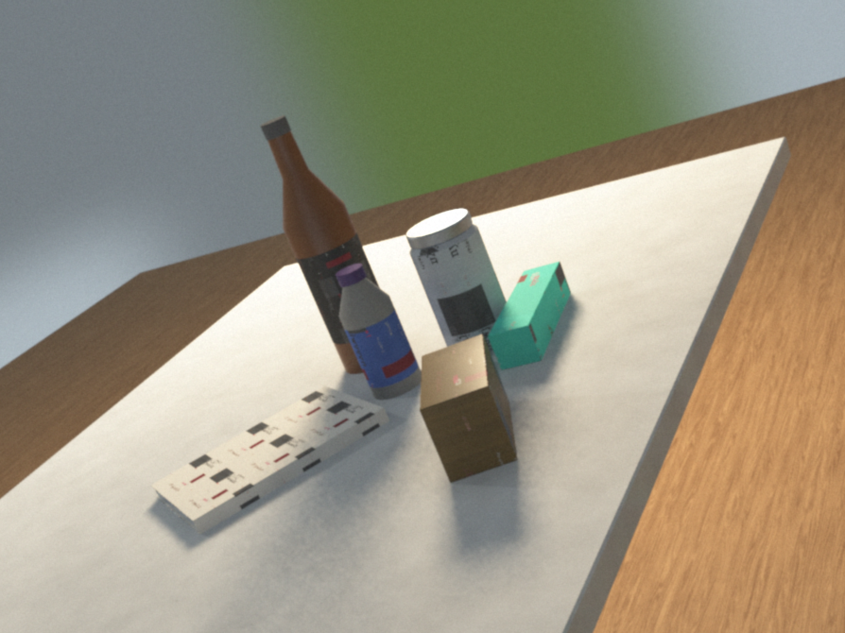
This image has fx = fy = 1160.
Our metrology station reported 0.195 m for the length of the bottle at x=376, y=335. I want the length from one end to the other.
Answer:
0.195 m
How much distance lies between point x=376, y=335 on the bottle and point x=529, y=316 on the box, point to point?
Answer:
approx. 0.213 m
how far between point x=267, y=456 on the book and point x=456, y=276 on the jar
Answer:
approx. 0.359 m
